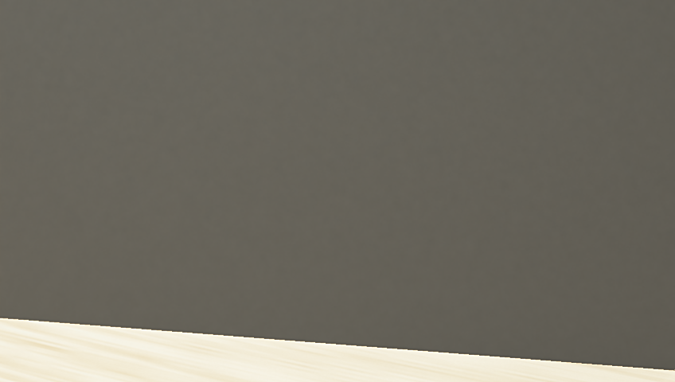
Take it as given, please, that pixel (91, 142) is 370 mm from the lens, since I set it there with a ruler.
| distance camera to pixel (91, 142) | 370 mm |
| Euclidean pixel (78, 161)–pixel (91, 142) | 14 mm |
